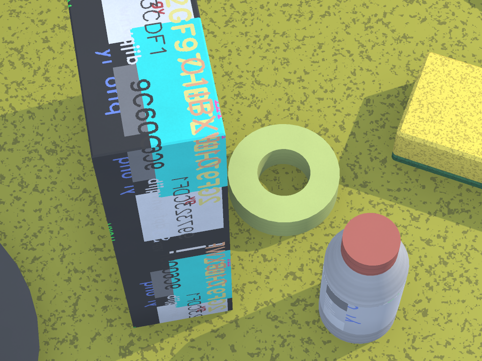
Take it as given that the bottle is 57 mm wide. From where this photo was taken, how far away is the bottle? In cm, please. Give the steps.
Actual span = 5.7 cm (given)
Opposite edges: (322, 270), (404, 286)
Span in pixels = sqrt((404 - 322)^2 + (286 - 270)^2) = 84 px
Focal length: about 1200 px
Depth = focal length * actual span / span in pixels = 1200 * 5.7 / 84 = 81.4 cm
